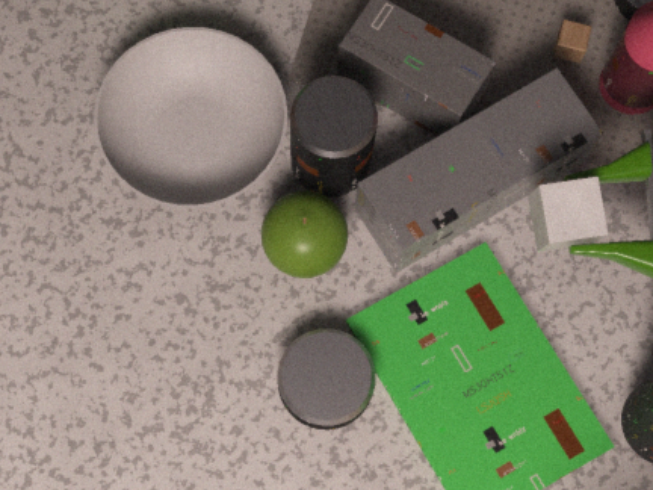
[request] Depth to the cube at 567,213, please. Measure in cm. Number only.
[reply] 99
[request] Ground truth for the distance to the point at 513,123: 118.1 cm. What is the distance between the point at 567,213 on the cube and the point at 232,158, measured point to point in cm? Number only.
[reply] 35.1
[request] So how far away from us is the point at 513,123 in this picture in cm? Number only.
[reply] 118.1
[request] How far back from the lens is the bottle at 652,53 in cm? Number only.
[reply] 115.4
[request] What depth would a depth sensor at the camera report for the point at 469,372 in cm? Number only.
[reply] 118.3
